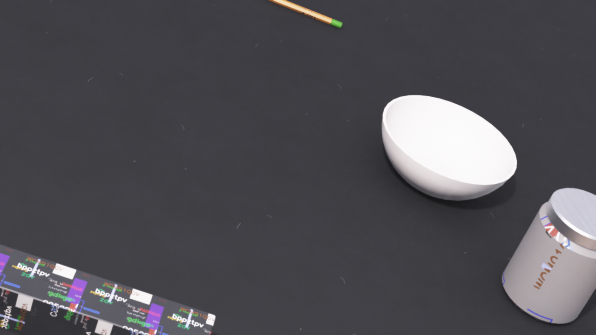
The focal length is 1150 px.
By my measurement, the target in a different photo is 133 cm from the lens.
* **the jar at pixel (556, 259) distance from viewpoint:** 106 cm.
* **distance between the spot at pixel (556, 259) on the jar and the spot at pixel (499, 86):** 45 cm.
